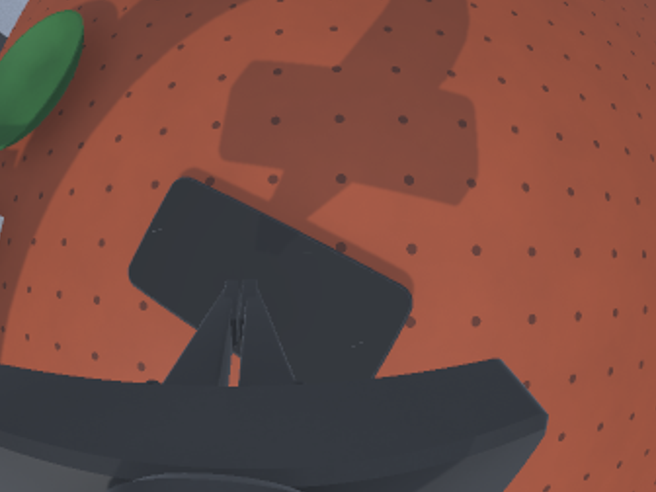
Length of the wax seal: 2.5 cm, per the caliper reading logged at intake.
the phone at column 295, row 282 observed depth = 17.2 cm.
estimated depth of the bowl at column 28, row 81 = 21.3 cm.
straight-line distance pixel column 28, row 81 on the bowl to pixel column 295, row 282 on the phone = 34.7 cm.
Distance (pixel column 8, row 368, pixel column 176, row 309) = 11.9 cm.
